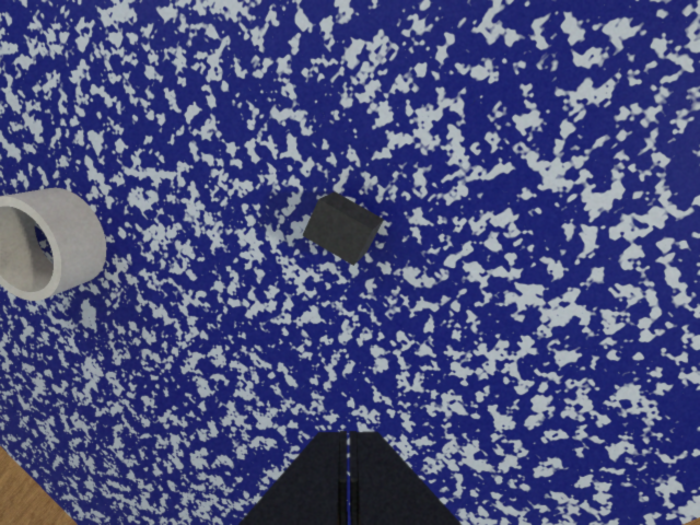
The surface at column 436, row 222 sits 12.9in from the camera.
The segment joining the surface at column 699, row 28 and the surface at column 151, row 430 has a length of 21.6in.
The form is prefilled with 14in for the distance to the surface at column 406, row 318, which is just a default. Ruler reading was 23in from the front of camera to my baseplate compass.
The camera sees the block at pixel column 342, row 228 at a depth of 12.4in.
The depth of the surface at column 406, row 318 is 14.1in.
